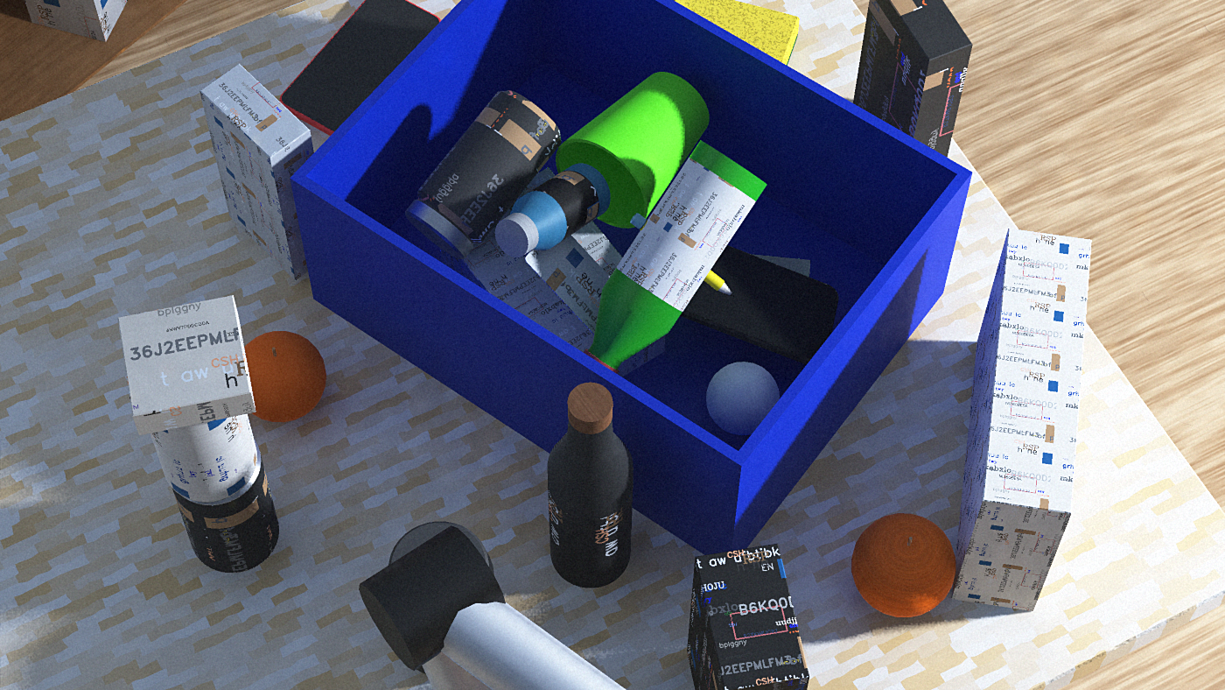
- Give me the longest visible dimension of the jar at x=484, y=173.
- ~0.13 m.
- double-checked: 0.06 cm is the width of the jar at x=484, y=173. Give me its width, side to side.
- That 0.06 cm doesn't fit this picture. I'd estimate 0.06 m.
